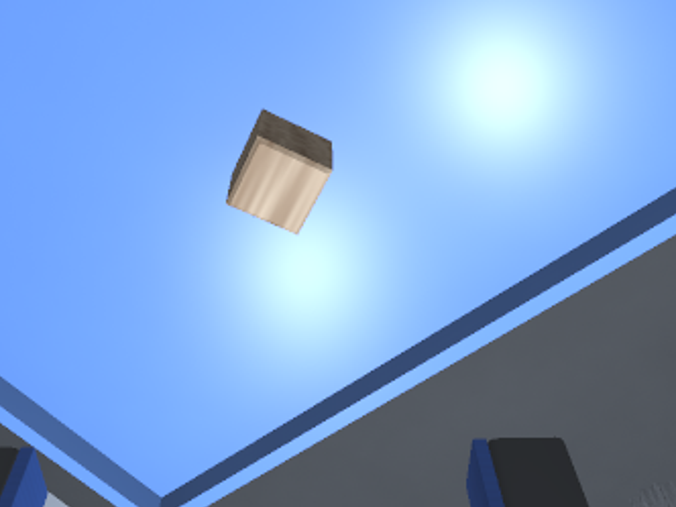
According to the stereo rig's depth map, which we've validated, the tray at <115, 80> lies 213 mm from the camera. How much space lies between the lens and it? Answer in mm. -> 213 mm
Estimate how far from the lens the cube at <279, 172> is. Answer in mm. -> Around 204 mm
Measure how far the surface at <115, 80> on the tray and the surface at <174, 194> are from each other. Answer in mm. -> Around 35 mm
